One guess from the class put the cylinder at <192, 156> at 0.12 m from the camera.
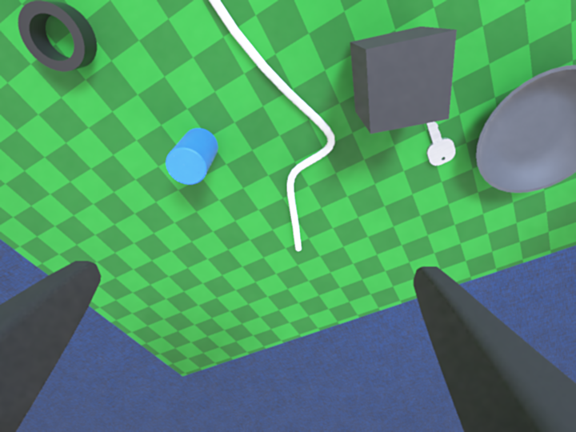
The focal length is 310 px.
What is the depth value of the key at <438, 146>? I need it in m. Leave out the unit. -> 0.301
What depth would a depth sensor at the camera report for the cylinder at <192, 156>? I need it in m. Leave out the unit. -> 0.255
